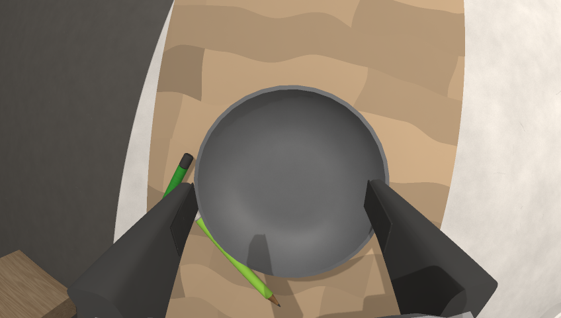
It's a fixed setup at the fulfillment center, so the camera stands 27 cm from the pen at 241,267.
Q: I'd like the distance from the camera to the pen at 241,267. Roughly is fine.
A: 27 cm
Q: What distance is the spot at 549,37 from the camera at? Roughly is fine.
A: 22 cm
